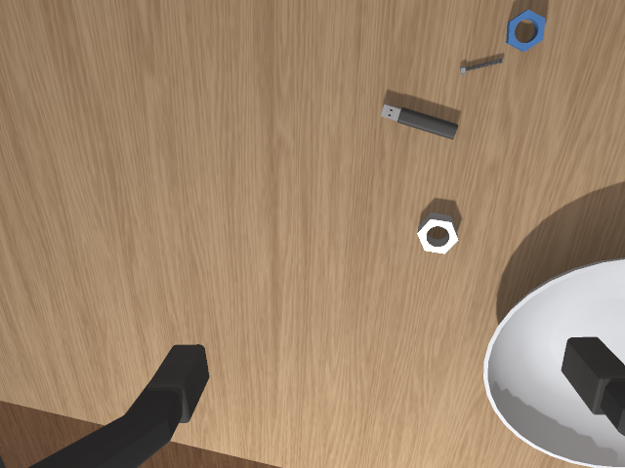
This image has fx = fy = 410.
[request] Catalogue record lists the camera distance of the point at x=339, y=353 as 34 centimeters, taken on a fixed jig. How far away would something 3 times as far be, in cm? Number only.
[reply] 102
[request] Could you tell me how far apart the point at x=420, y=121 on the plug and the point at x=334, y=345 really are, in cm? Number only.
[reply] 19.2
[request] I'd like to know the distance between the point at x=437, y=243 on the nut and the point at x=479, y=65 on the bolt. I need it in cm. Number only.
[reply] 11.1
